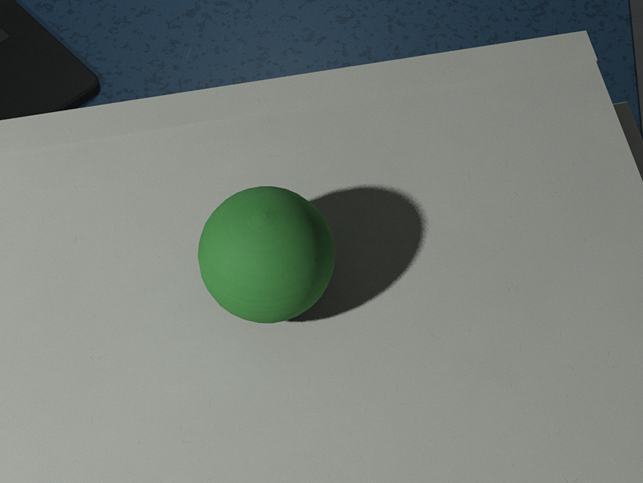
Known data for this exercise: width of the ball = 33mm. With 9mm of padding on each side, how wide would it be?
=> 51mm
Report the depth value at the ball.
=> 303mm
